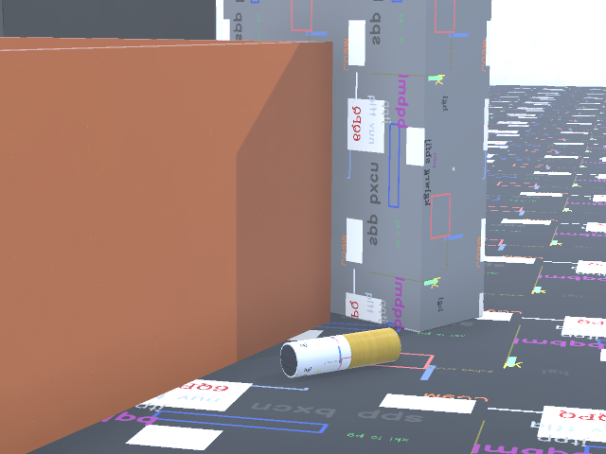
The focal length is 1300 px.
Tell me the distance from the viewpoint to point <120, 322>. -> 60.6 cm
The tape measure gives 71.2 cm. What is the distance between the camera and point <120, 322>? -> 71.2 cm
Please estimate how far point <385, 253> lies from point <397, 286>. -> 2.4 cm
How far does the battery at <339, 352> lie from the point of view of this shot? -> 79.5 cm
